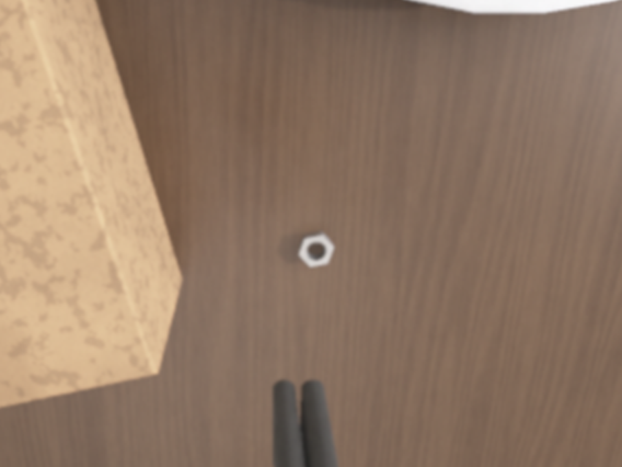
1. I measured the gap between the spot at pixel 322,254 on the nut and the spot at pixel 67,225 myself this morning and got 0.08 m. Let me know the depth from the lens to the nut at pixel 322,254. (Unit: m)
0.18
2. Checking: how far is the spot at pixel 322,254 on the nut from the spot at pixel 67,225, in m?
0.08
